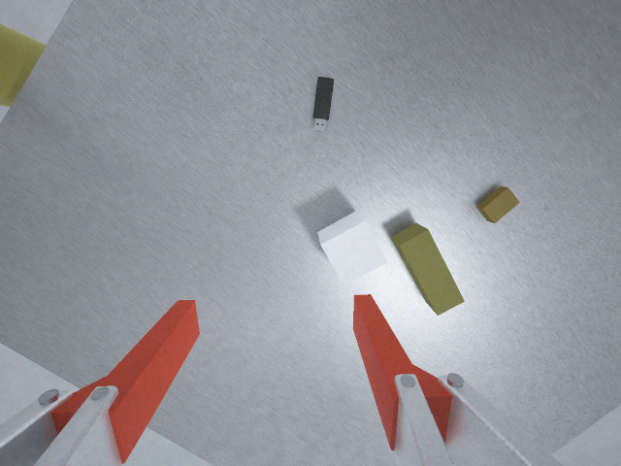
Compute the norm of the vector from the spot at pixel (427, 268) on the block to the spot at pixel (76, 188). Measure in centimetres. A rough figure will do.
42 cm
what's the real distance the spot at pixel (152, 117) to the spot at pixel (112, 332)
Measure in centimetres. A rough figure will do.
28 cm
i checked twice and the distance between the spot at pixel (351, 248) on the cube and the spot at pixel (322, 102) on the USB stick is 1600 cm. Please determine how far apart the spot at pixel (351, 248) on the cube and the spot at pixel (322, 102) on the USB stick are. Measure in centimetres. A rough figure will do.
Roughly 16 cm. The 1600 cm figure must have the wrong number or unit.
